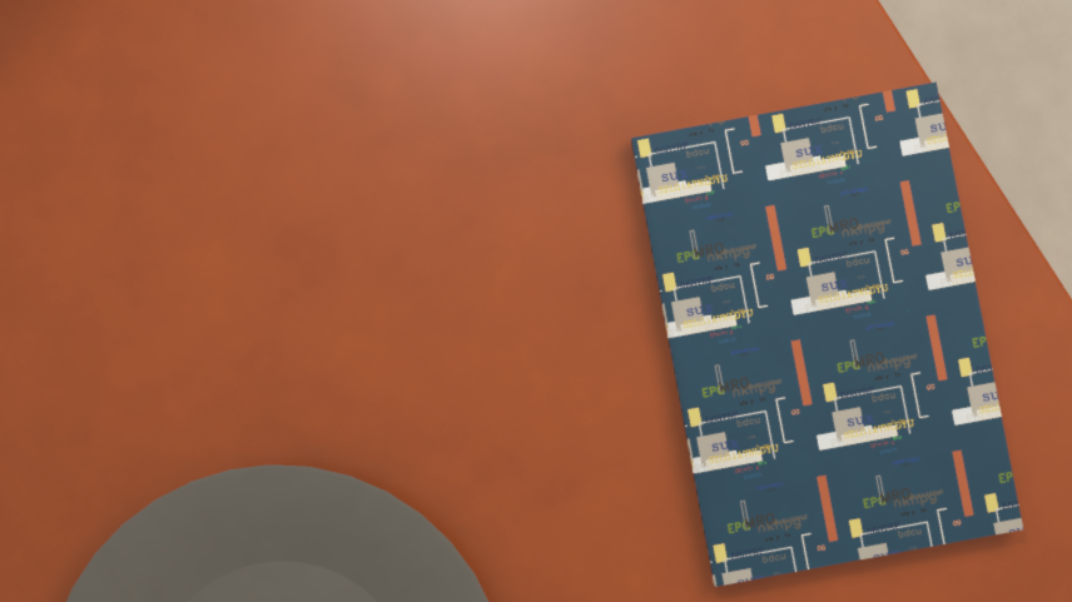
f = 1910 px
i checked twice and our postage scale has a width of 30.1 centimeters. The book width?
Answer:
16.3 centimeters.
